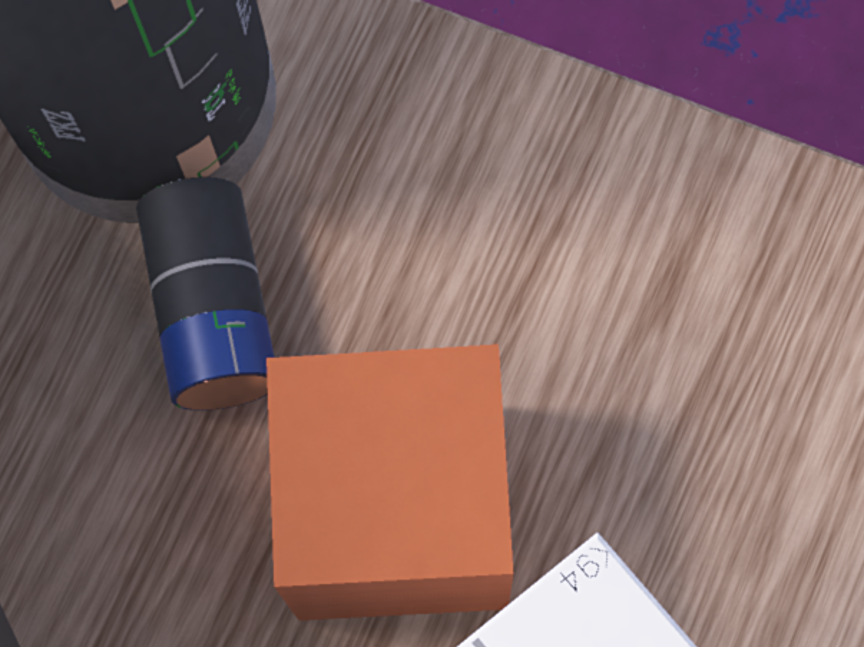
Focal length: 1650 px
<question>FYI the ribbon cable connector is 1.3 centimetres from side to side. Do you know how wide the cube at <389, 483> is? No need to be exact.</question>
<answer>approximately 5 centimetres</answer>
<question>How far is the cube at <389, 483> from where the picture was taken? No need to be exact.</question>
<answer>approximately 35 centimetres</answer>
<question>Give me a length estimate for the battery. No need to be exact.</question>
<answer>approximately 5 centimetres</answer>
